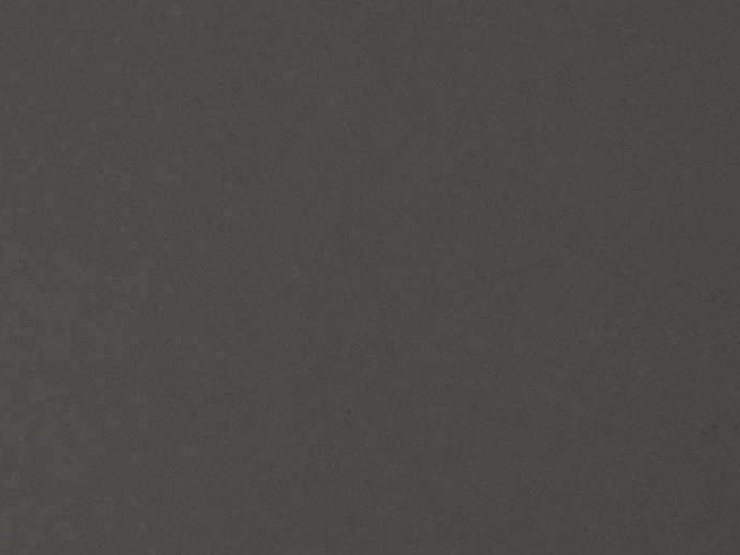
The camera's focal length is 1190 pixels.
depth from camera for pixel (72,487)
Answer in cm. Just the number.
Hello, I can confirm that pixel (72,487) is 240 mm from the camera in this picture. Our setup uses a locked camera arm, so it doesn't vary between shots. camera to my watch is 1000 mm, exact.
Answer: 24
